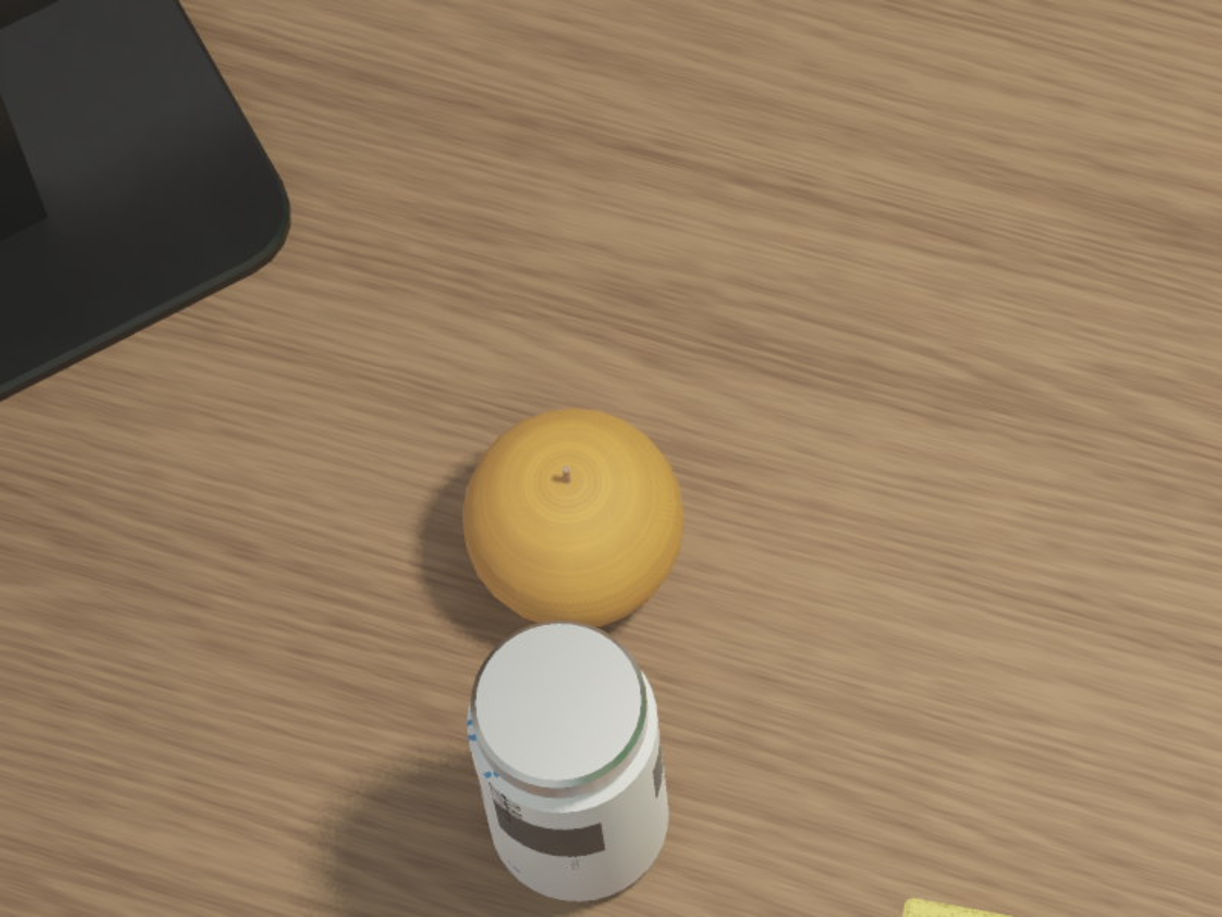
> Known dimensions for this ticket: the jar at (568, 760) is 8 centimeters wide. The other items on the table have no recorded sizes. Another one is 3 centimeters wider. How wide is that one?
11 centimeters
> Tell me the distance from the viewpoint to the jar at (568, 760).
192 centimeters
